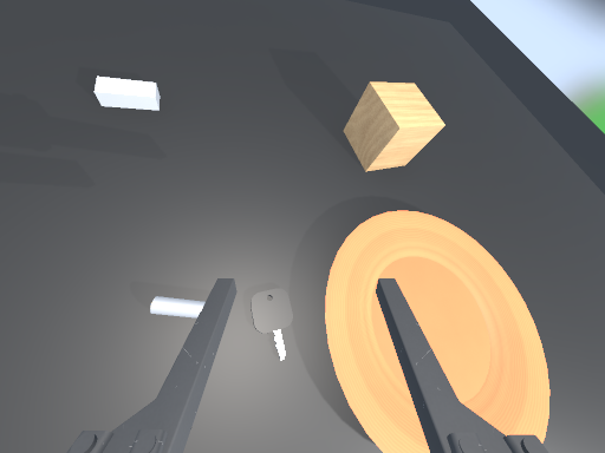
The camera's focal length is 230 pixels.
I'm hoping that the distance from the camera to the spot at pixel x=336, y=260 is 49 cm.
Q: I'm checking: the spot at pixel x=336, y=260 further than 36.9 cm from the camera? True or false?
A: false
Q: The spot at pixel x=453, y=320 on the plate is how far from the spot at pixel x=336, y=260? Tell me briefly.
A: Just about 11.9 cm.
